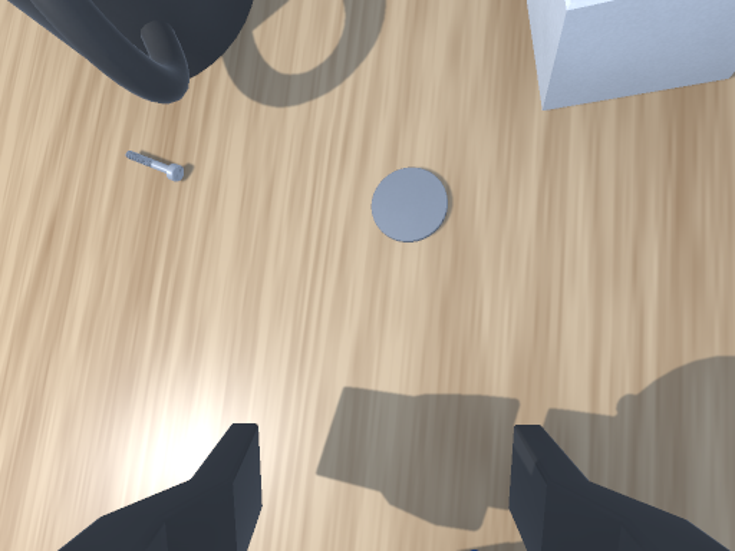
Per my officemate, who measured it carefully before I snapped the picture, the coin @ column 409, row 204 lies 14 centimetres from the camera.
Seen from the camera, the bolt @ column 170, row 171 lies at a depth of 15.8 centimetres.
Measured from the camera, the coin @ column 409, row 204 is 14 centimetres away.
